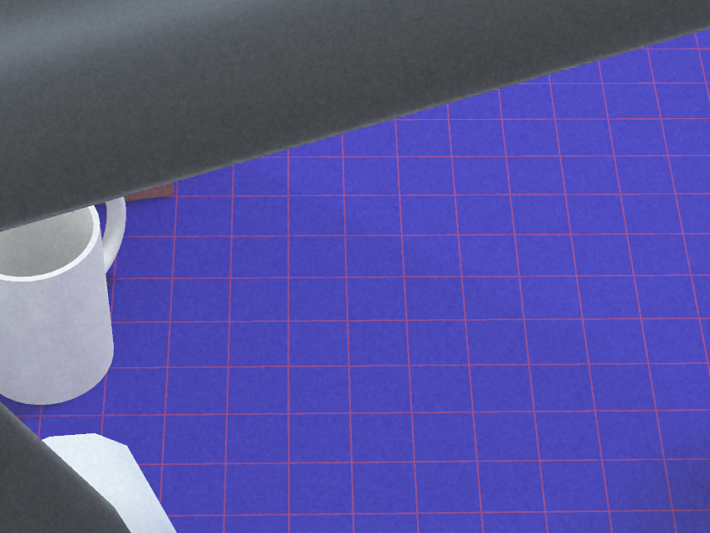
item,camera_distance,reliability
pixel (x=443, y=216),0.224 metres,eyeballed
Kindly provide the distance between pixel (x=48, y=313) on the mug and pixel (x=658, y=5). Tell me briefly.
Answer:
roughly 0.405 metres
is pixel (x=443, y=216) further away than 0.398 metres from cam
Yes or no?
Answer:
yes
